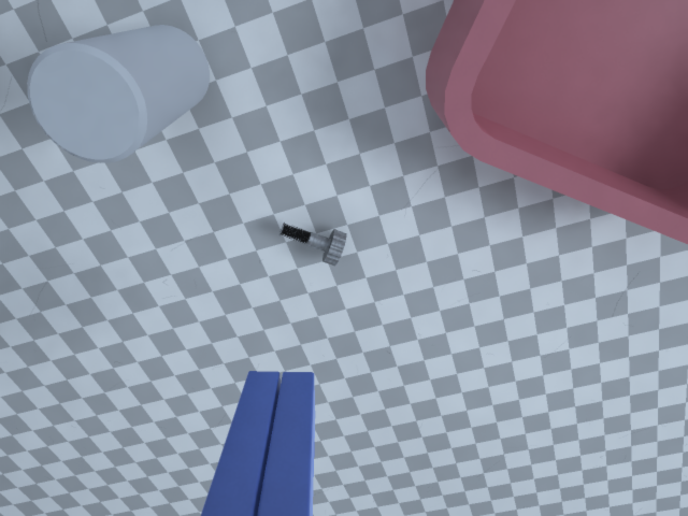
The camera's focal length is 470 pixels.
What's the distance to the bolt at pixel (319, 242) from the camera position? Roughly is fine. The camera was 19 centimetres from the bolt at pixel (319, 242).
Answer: 19 centimetres
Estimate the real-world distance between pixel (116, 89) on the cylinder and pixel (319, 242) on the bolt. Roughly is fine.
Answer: Approximately 10 centimetres
